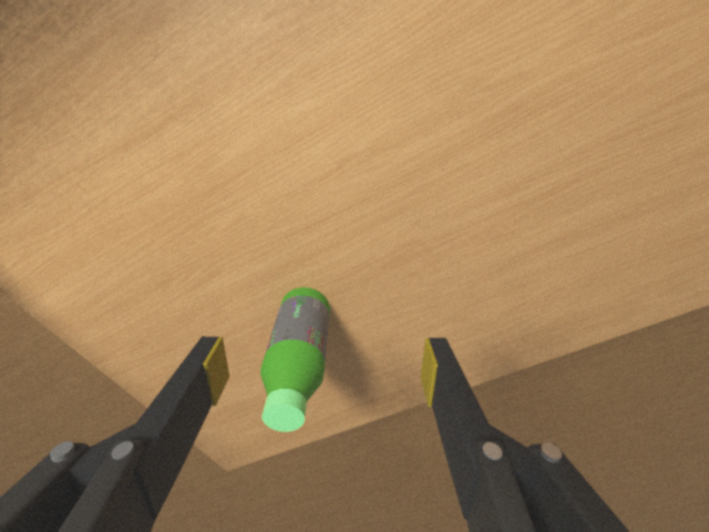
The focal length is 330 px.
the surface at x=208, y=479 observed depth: 203 centimetres
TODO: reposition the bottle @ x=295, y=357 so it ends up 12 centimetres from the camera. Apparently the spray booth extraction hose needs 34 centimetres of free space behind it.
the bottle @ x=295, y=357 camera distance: 26 centimetres
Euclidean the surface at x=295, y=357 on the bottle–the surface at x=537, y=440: 214 centimetres
